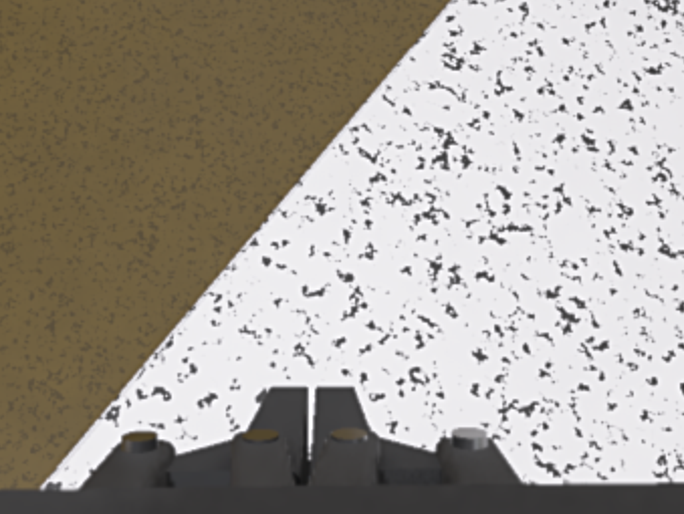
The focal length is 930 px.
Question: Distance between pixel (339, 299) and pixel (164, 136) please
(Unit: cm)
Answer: 111.8 cm.

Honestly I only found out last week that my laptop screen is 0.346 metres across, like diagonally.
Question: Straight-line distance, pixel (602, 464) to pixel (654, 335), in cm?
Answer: 5.5 cm.

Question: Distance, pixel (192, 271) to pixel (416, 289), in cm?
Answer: 99.7 cm.

